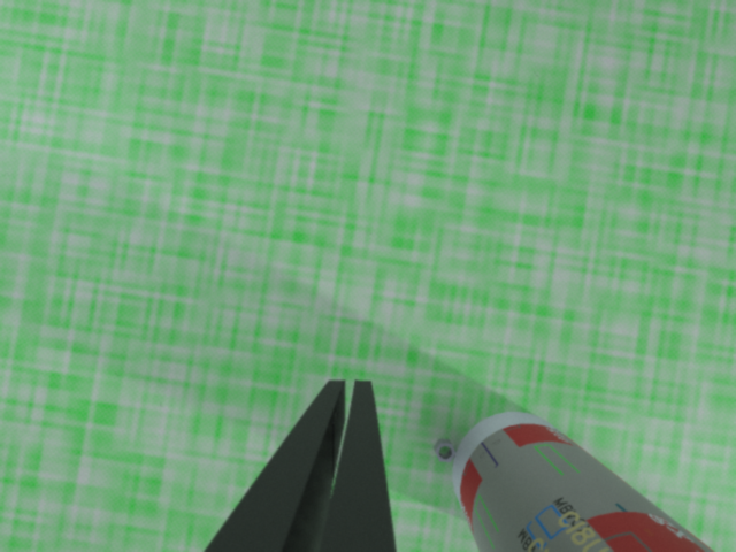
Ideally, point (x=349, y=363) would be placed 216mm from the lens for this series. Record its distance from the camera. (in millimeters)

179 mm

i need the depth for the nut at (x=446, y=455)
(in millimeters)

176 mm

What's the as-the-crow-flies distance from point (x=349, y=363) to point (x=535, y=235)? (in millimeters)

122 mm

